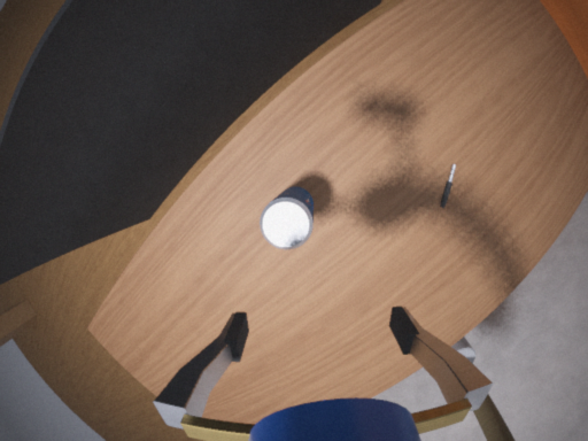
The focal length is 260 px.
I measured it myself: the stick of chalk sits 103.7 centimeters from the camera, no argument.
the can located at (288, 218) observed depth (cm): 24.6
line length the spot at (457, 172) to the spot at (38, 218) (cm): 83.5
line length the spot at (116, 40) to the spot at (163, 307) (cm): 48.1
